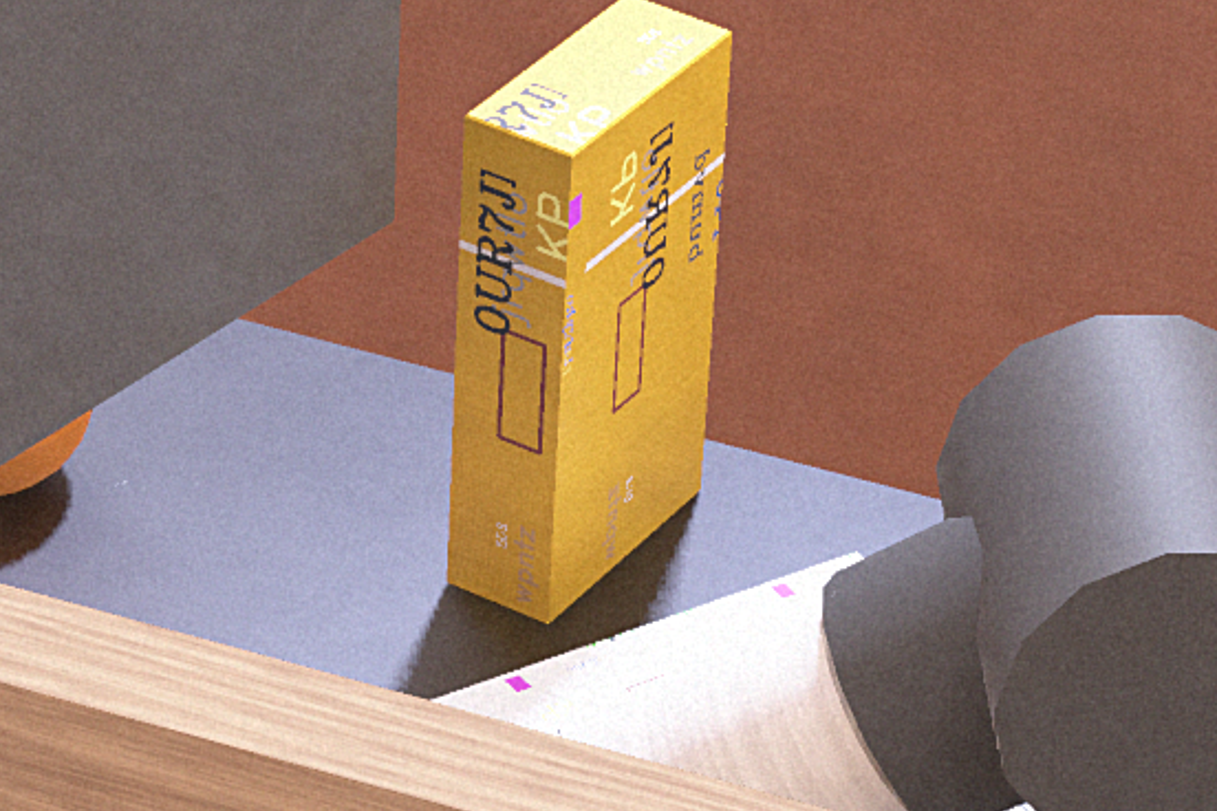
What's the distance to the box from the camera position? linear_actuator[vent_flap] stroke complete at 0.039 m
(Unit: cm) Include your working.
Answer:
Actual size: about 18.8 cm
Opposite edges: (561, 612), (602, 14)
Size in pixels = sqrt((602 - 561)^2 + (612 - 14)^2) = 599 px
Focal length: about 5770 px
Distance from the camera = focal length * actual size / size in pixels = 5770 * 18.8 / 599 = 181.1 cm
